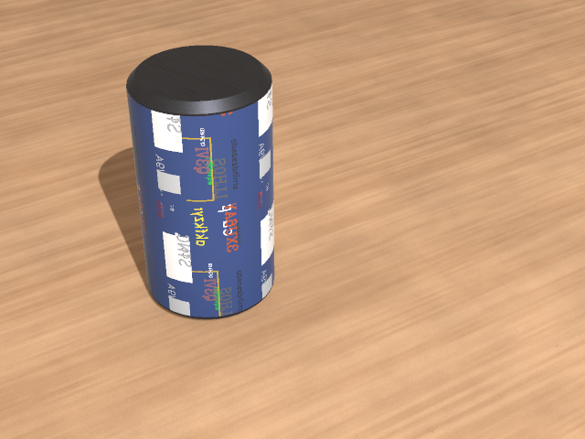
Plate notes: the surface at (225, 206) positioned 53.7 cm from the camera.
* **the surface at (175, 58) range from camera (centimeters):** 54.6
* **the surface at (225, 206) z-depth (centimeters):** 53.7
